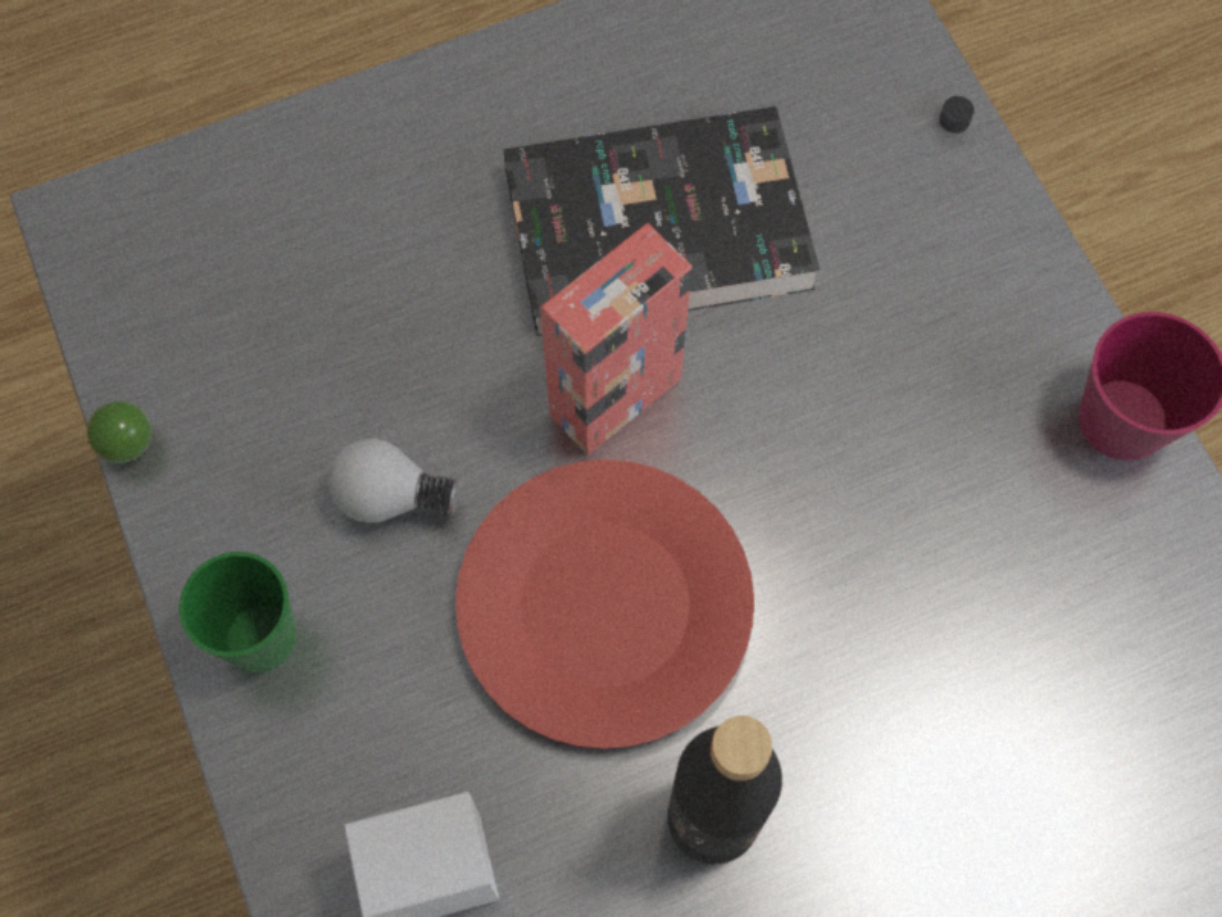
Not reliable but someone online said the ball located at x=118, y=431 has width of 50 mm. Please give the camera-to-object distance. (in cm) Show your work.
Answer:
Actual span ≈ 4.1 cm
Opposite edges: (97, 409), (140, 453)
Apparent span = √((140 - 97)² + (453 - 409)²) = 62 px
Focal length ≈ 1570 px
Distance = focal length · actual span / apparent span = 1570 · 4.1 / 62 = 103.8 cm
